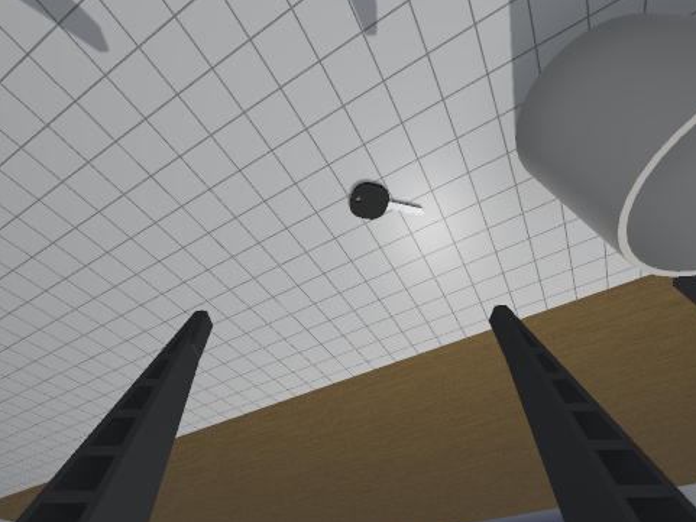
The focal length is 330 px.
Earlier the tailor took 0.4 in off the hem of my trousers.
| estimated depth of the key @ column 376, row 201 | 8 in |
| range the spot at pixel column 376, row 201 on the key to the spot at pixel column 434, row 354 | 61 in |
